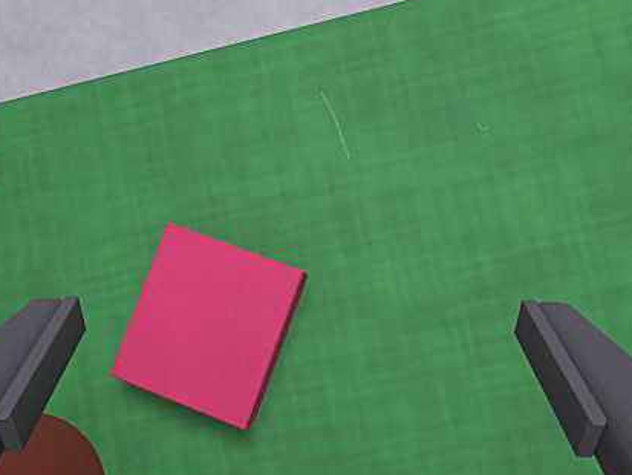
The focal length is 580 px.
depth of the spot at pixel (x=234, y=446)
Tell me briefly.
268mm, roughly.
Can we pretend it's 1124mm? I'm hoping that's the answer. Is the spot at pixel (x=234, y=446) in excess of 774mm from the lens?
no
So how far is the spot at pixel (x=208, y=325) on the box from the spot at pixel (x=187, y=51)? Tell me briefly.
approx 926mm
